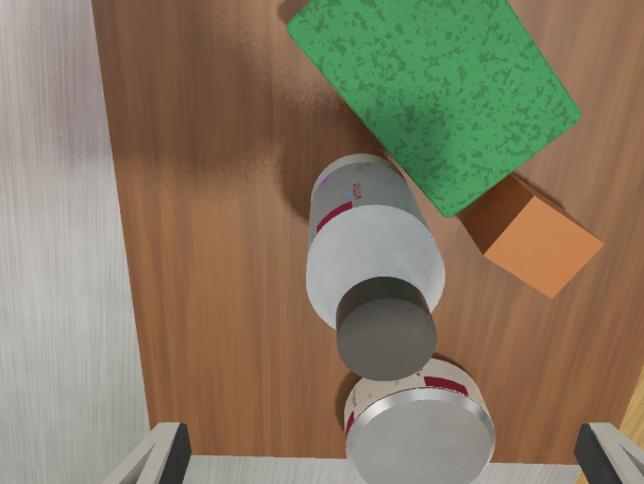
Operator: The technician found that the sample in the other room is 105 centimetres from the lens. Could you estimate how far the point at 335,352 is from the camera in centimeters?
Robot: 29.8 centimetres
